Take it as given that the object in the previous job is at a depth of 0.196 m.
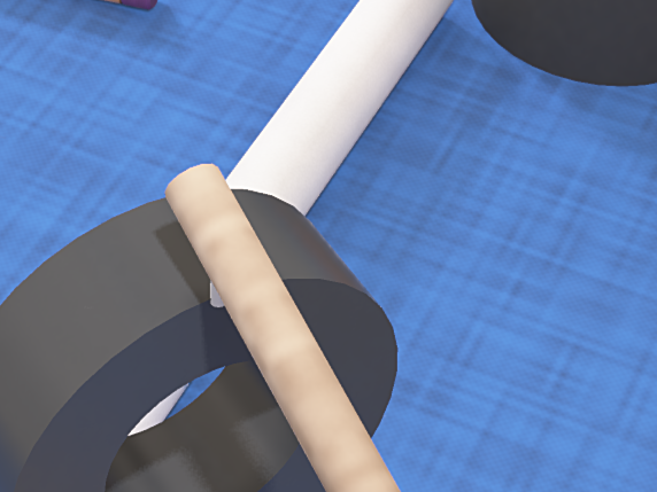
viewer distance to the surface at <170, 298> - 0.261 m
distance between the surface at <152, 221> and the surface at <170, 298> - 0.014 m
